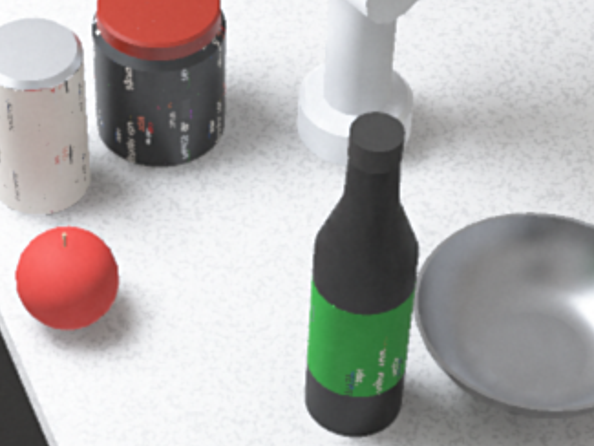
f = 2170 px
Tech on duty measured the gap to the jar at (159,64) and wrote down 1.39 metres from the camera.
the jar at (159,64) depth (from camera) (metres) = 1.39
